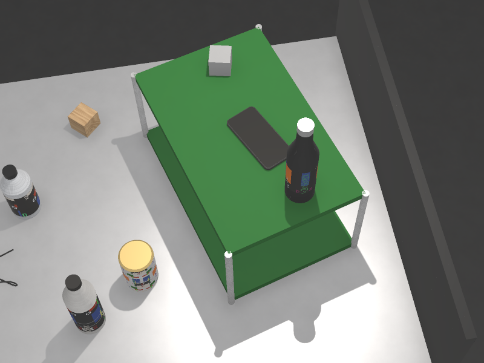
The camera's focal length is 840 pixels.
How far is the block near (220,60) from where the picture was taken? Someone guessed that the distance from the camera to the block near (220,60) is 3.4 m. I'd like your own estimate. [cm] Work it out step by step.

Actual span ≈ 4.7 cm
Edges: (209, 60), (231, 60)
Apparent span = 231 − 209 = 22 px
Distance from the camera = focal length × actual span / apparent span = 840 × 4.7 / 22 = 179.5 cm
